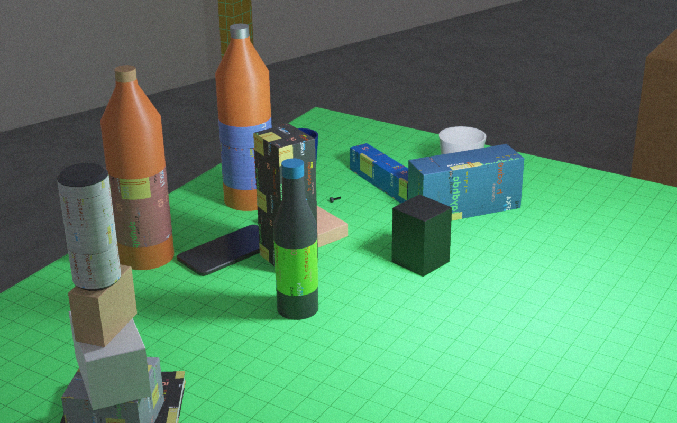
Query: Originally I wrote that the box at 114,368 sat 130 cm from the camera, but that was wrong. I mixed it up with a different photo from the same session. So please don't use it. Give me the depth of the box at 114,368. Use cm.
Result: ~115.2 cm
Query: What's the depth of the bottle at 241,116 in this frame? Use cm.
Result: ~169.1 cm
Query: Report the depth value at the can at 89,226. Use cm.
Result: ~110 cm
